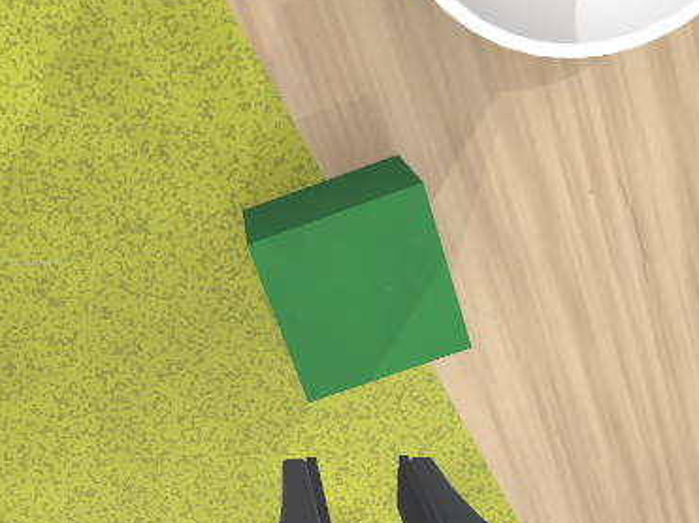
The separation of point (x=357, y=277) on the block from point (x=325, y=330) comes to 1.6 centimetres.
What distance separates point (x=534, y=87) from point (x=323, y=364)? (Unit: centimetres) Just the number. 9.1
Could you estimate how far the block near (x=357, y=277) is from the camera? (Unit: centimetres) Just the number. 19.8
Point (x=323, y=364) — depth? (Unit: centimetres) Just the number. 20.6
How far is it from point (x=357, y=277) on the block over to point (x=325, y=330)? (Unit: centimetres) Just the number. 1.6
